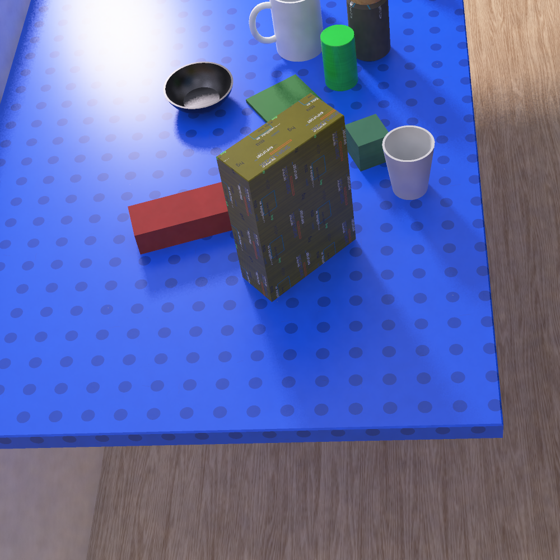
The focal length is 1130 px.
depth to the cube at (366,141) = 5 feet
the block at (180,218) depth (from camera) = 4.9 feet
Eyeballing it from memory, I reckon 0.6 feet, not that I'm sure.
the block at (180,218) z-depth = 4.9 feet
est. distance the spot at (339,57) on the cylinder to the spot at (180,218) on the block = 1.1 feet
